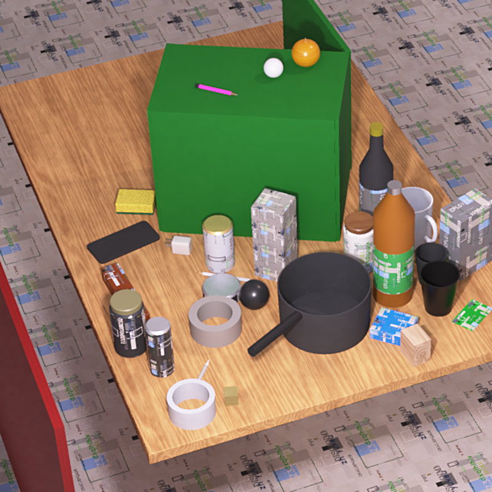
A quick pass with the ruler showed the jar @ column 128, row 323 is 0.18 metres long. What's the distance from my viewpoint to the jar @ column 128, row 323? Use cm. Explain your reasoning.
Physical size = 18.0 cm (given)
Endpoints: (124, 289), (132, 357)
Size in pixels = √((132 − 124)² + (357 − 289)²) = 68 px
Focal length ≈ 1750 px
Depth = focal length × physical size / size in pixels = 1750 × 18.0 / 68 = 463.2 cm
